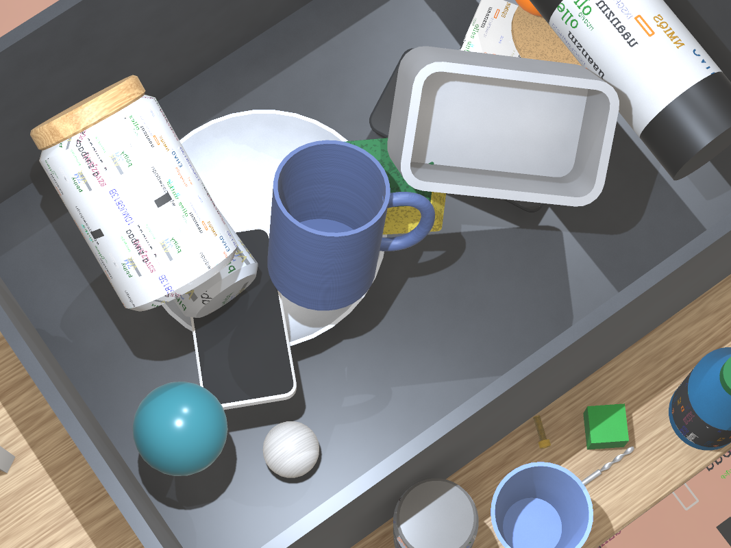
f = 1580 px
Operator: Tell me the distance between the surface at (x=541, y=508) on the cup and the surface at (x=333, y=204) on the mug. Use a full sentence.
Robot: As the crow flies, the surface at (x=541, y=508) on the cup to the surface at (x=333, y=204) on the mug is 0.284m.
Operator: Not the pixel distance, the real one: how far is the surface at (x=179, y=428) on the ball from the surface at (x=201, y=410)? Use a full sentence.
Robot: Between the surface at (x=179, y=428) on the ball and the surface at (x=201, y=410), the distance is 0.02m.
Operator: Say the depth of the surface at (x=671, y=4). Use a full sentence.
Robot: The camera is separated from the surface at (x=671, y=4) by 1.316m.
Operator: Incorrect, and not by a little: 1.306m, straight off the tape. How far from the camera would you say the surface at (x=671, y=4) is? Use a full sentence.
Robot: Relative to the camera, the surface at (x=671, y=4) sits at a depth of 1.306m.
